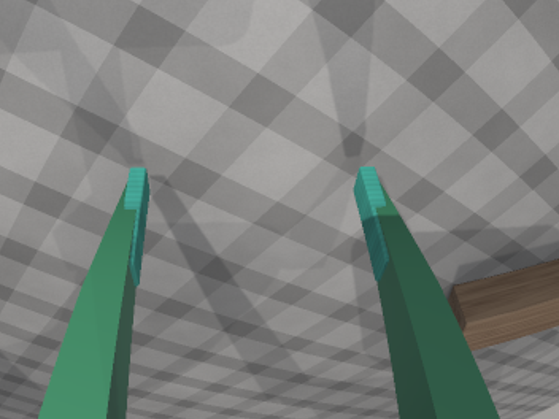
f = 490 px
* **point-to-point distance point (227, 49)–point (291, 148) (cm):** 4.1
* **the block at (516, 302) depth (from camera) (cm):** 22.2
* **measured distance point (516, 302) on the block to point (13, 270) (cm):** 23.6
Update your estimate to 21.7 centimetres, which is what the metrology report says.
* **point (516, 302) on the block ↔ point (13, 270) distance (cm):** 21.7
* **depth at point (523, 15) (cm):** 11.5
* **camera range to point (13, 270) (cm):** 17.2
